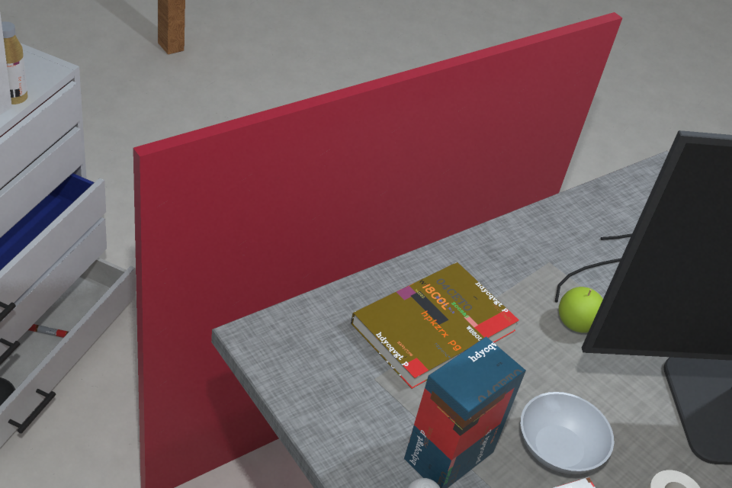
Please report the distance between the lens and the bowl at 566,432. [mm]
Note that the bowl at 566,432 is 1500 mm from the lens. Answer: 1500 mm
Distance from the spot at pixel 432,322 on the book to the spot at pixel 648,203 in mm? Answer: approximately 450 mm
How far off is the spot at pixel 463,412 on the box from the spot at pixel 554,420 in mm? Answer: approximately 287 mm
